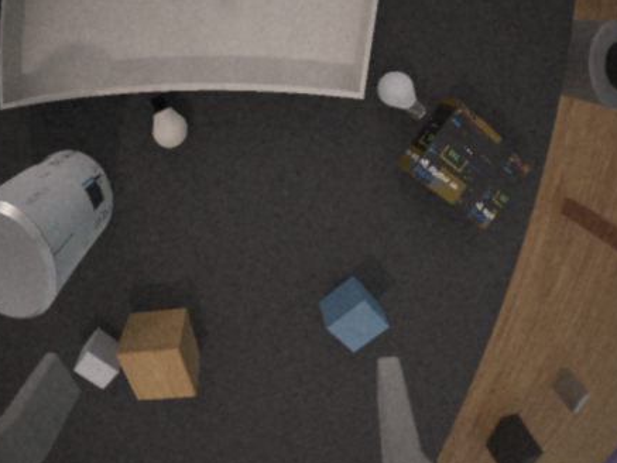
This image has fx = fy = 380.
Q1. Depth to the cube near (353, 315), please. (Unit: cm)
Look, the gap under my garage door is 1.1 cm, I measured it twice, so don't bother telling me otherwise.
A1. About 29.5 cm

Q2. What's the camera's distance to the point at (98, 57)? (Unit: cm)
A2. About 22 cm

